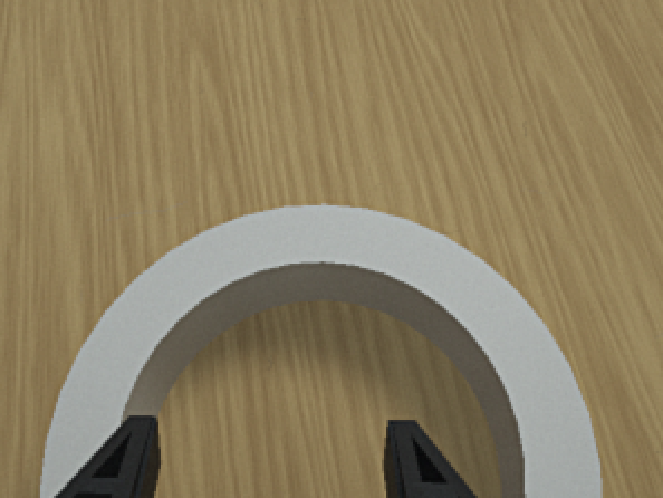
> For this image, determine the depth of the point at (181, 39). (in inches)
8.3 inches, roughly.
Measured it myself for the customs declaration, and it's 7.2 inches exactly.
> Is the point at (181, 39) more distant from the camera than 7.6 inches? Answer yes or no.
no
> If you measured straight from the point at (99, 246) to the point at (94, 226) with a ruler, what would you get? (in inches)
Straight line: 0.2 inches.
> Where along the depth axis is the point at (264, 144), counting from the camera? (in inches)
6.7 inches.
